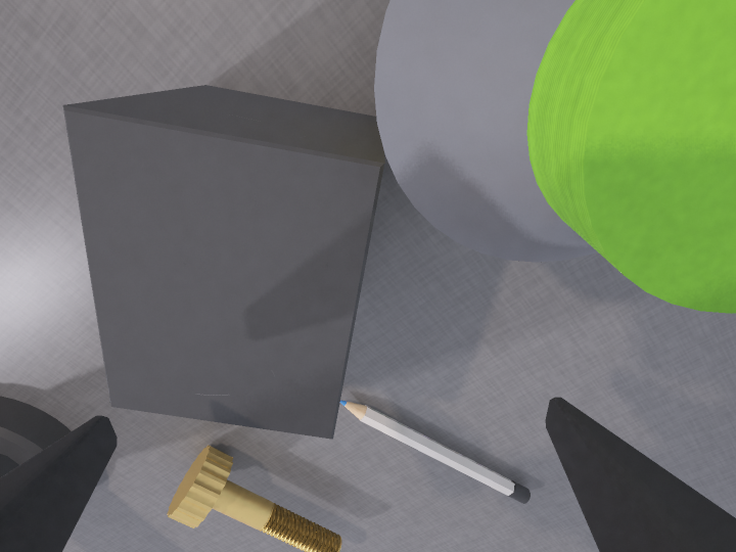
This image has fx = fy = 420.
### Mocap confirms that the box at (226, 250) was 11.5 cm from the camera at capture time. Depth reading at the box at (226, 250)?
11.5 cm.

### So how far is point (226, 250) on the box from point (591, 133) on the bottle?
10 cm.

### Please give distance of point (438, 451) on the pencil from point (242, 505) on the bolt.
13.1 cm.

